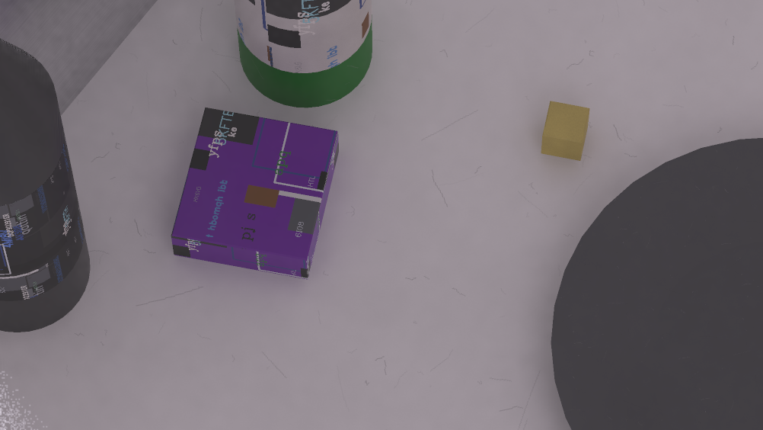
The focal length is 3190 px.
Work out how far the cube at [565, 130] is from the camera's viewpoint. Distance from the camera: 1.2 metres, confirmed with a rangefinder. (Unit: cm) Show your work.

Distance = 120.0 cm, as given
There's nothing to calculate: the depth is 120.0 cm.
